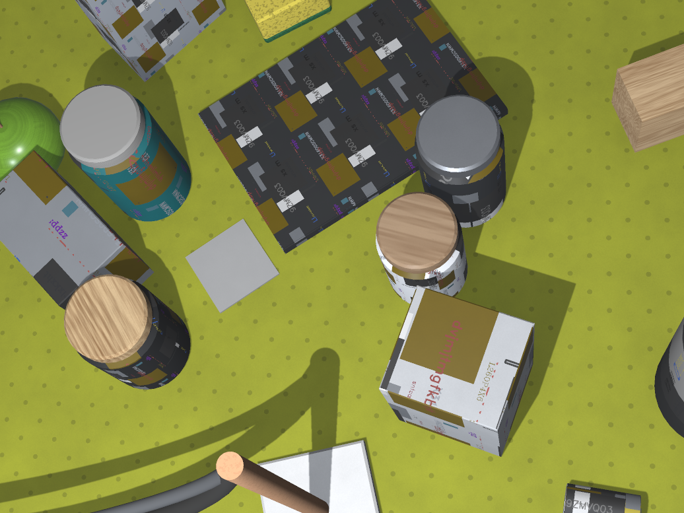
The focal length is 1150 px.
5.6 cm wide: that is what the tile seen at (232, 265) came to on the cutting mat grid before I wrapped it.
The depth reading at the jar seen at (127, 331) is 80.4 cm.
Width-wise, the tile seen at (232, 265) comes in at 5.6 cm.
